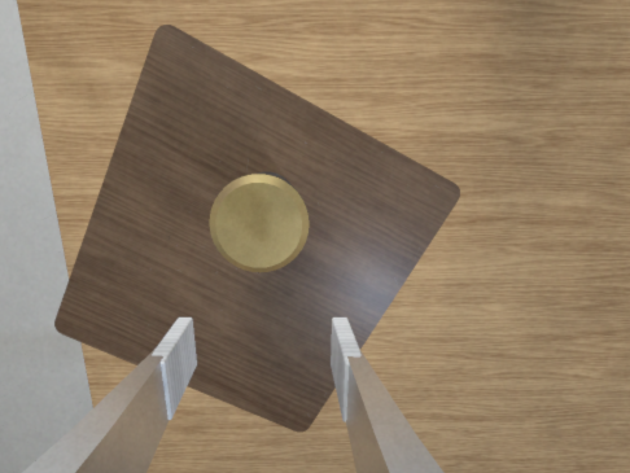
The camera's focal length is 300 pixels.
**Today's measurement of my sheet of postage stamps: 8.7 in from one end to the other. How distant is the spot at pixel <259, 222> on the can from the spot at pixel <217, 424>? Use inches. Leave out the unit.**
11.8

